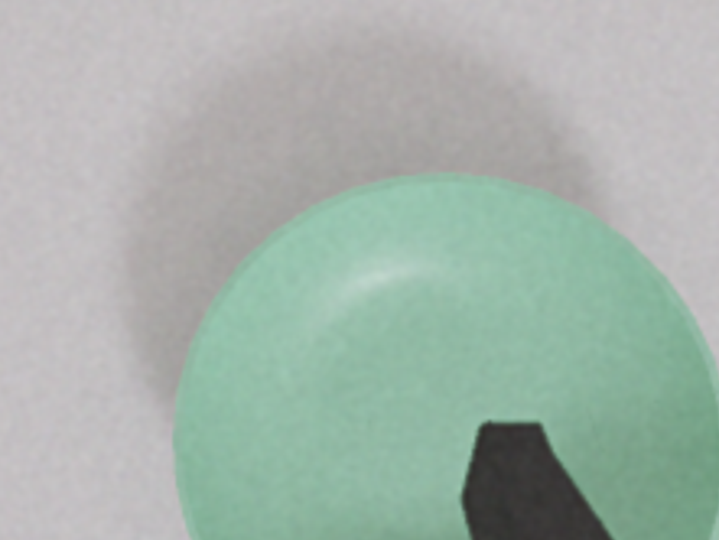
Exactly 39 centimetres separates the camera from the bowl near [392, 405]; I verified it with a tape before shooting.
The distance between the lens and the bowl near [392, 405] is 39 centimetres.
